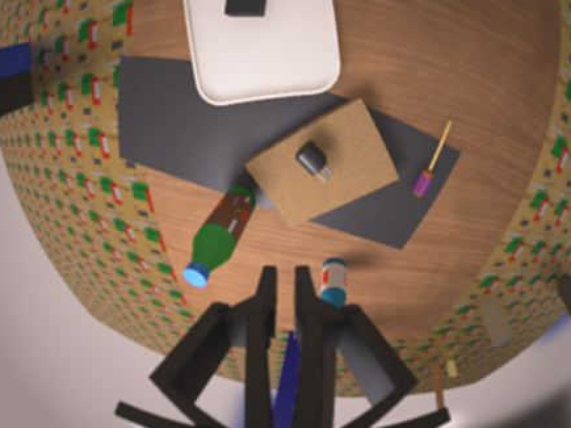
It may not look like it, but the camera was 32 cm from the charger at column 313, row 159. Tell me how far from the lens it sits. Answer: 32 cm.
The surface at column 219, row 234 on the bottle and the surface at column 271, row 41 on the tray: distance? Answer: Approximately 31 cm.
